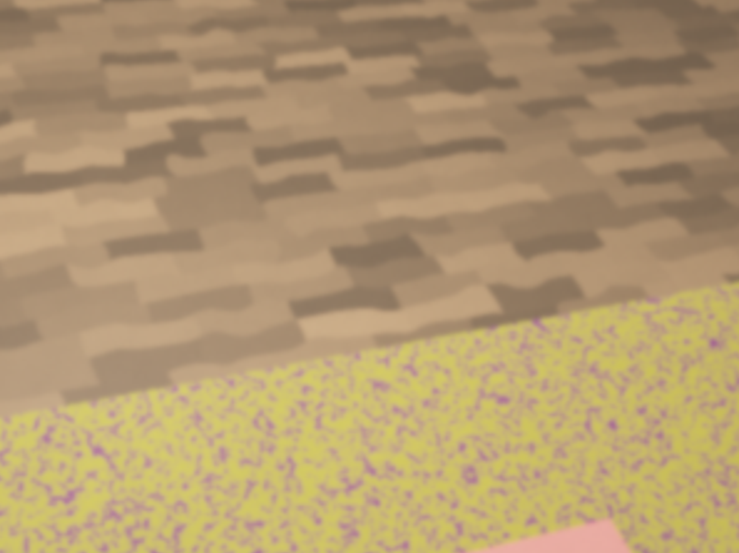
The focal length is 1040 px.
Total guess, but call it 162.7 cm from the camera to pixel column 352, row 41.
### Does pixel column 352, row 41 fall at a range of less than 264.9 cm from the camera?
yep

